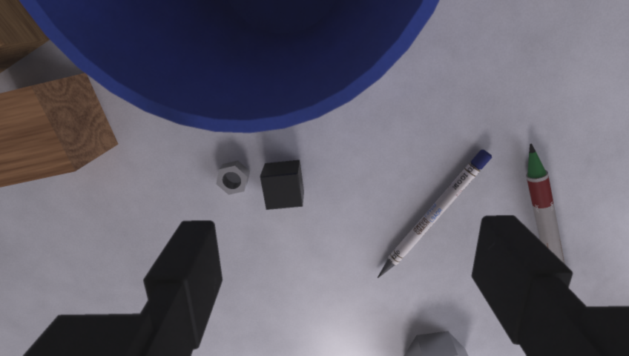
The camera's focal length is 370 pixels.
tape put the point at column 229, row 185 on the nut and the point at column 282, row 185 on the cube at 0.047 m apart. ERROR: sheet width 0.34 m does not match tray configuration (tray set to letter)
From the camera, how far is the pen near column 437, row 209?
0.273 m.
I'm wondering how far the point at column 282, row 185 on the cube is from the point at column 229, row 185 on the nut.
0.047 m.
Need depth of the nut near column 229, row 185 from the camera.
0.271 m.
